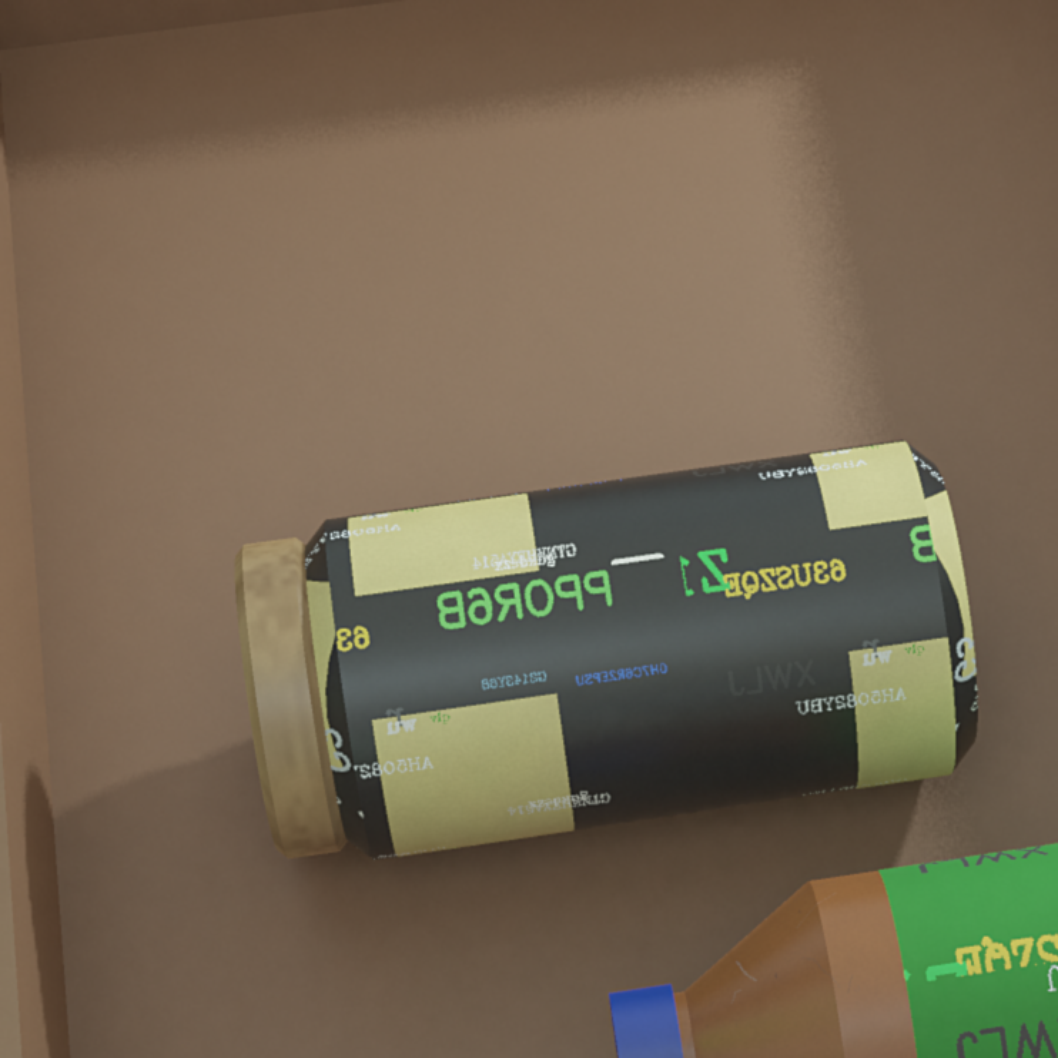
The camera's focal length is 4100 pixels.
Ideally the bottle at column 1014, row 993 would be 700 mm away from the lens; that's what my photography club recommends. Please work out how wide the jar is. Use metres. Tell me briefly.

Probably around 0.073 meters.

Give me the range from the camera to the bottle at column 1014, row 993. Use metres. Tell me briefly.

It's roughly 0.831 meters from the lens.

